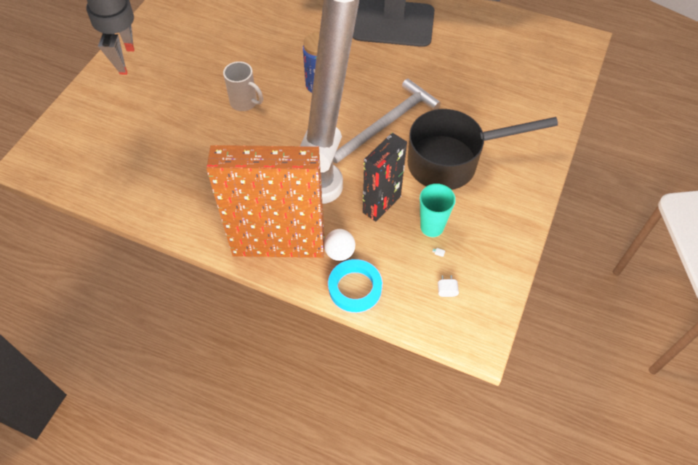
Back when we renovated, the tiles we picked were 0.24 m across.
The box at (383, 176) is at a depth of 1.38 m.
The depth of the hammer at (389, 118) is 1.63 m.
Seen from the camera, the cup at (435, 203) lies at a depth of 1.46 m.
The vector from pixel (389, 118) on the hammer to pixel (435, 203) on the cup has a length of 0.29 m.
